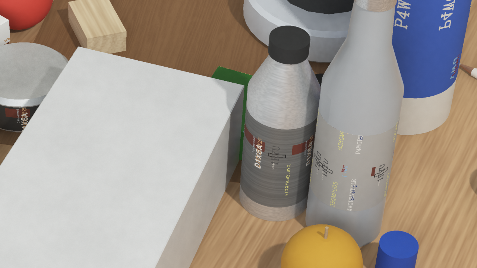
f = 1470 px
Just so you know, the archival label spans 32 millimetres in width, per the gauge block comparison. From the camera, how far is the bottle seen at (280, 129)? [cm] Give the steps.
Real size ~ 5.4 cm
Endpoints: (245, 119), (315, 127)
Size in the image = sqrt((315 - 245)**2 + (127 - 119)**2) = 70 px
Depth = focal length * real size / size in the image = 1470 * 5.4 / 70 = 113.4 cm
